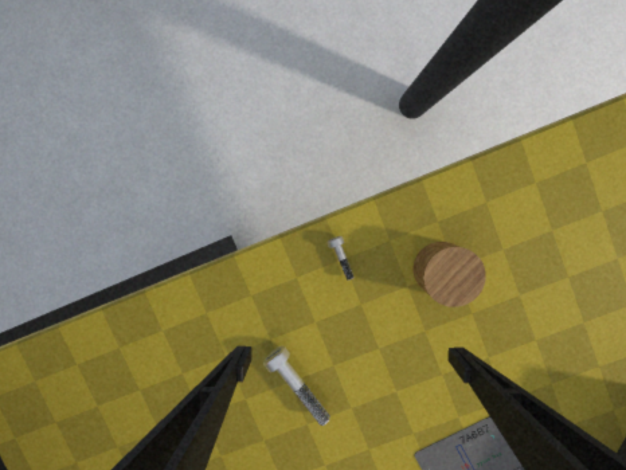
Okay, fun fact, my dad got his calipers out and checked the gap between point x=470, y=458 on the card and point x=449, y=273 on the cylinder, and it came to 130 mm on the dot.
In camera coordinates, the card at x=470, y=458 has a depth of 215 mm.
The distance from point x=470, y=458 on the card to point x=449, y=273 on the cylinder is 130 mm.
